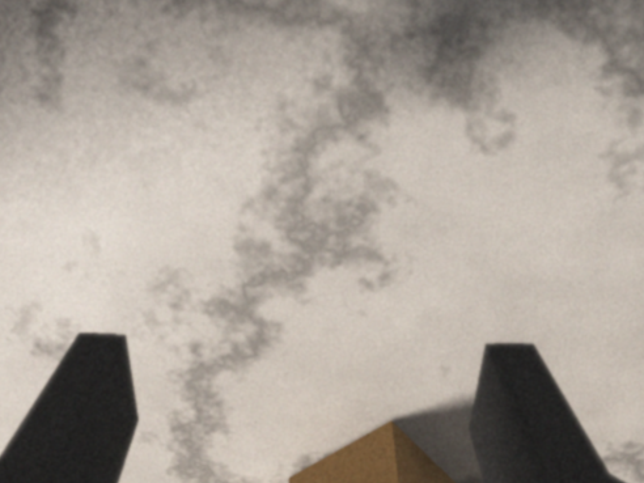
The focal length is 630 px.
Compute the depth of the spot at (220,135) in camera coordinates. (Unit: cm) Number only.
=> 19.7
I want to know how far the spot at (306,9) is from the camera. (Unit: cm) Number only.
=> 17.8
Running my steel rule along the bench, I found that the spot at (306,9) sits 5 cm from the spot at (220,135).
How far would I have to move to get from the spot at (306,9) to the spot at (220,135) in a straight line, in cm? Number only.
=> 5
